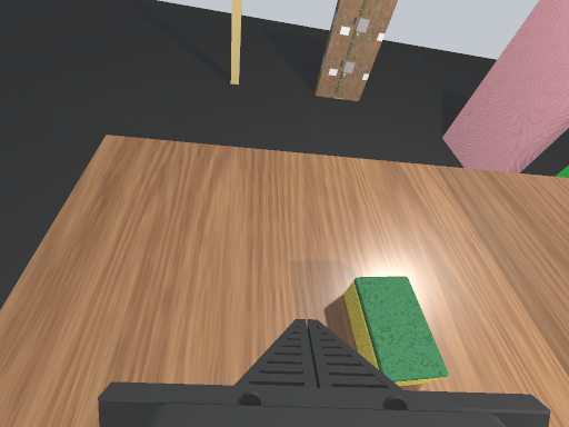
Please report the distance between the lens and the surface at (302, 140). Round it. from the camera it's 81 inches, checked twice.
Using the given value, 81 inches.

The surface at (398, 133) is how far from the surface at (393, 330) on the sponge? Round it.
It comes to 96 inches.

